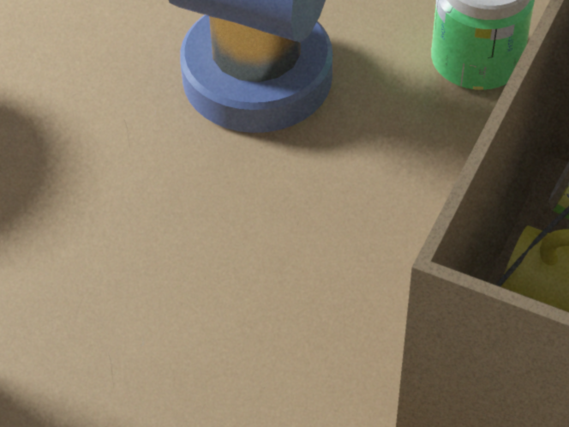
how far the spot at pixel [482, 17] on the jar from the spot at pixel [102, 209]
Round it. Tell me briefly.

Approximately 13 in.

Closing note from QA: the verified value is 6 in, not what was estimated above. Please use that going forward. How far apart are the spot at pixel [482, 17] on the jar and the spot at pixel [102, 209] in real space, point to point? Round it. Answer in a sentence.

The answer is 6 in.

